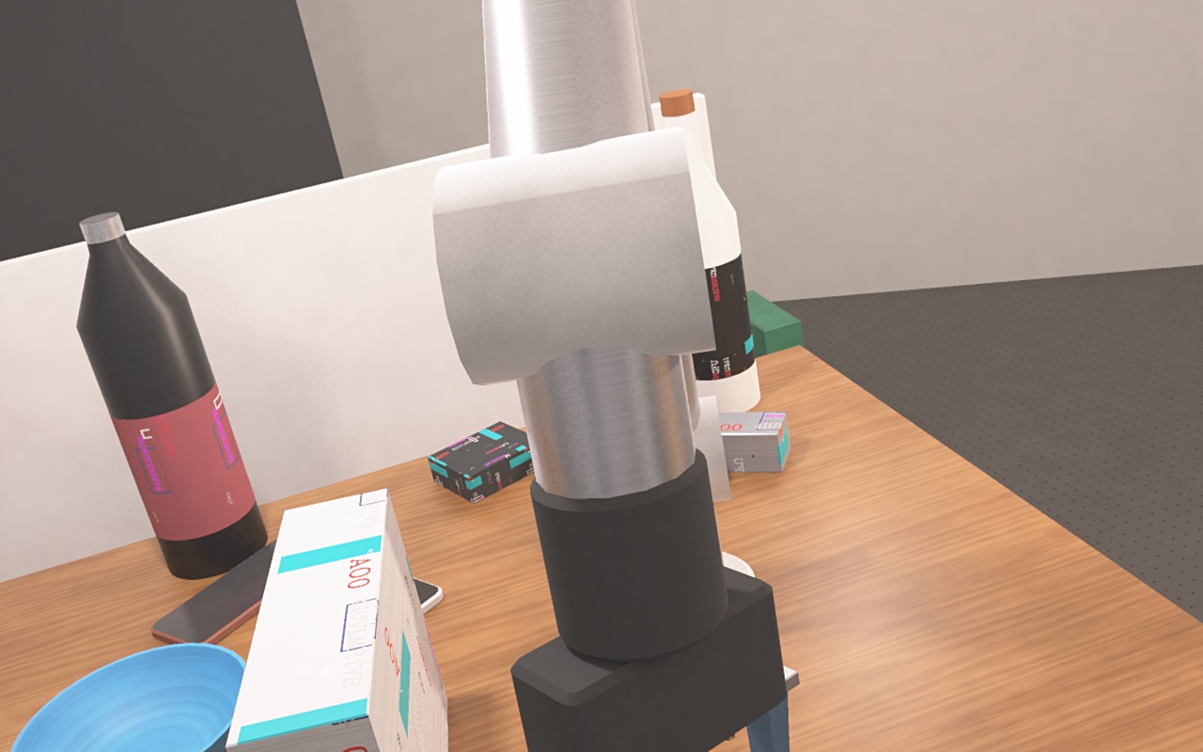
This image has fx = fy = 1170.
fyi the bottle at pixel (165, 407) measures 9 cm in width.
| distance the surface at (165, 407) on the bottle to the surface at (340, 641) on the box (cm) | 45 |
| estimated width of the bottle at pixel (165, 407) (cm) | 9 |
